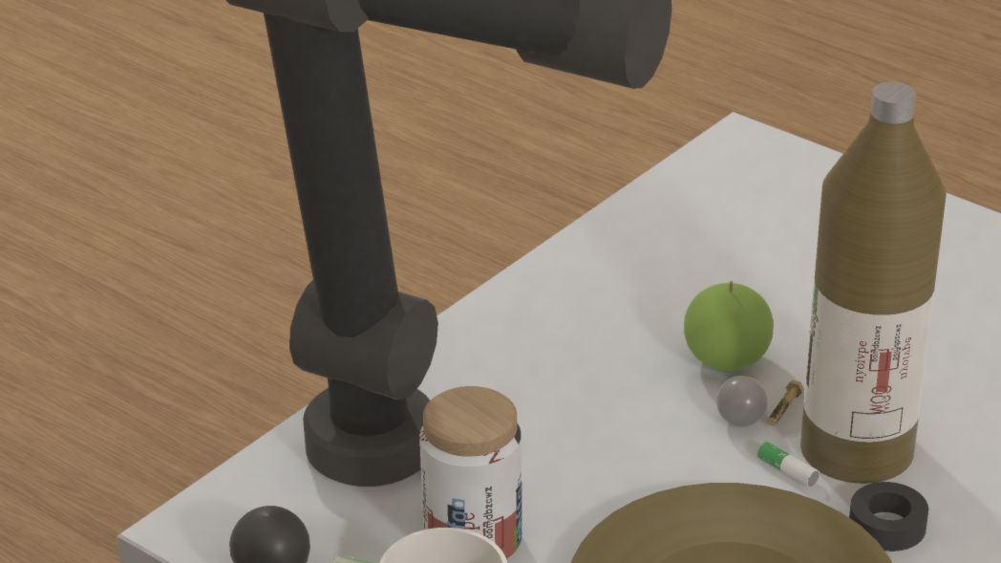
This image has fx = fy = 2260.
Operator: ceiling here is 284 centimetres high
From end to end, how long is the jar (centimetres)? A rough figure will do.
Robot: 10 centimetres.
